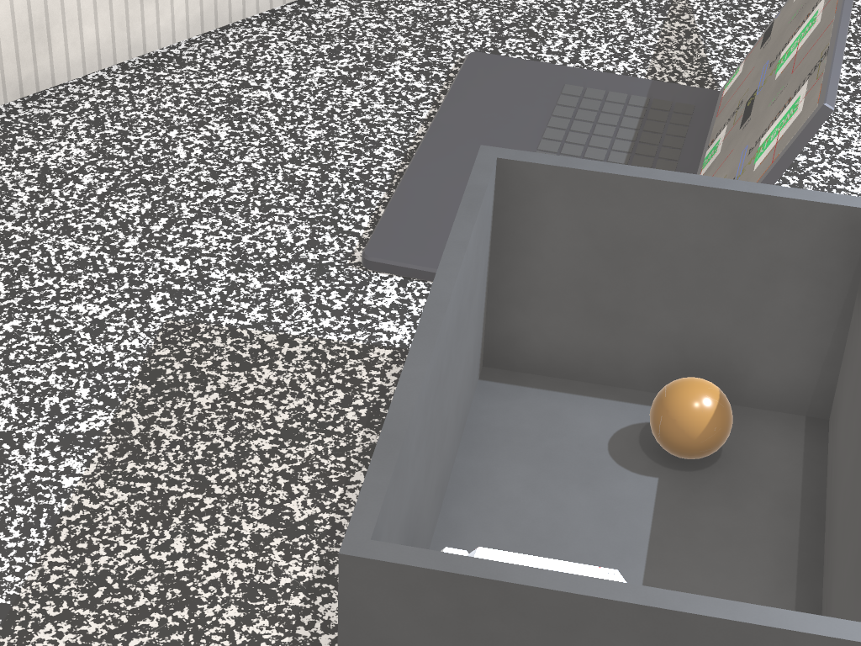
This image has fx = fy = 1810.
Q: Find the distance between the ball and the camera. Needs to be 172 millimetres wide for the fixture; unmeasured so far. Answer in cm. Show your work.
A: True size ≈ 5.1 cm
Edges: (650, 418), (731, 418)
Size in the image = 731 − 650 = 81 px
Distance from the camera = focal length × true size ÷ size in the image = 1810 × 5.1 ÷ 81 = 114.0 cm
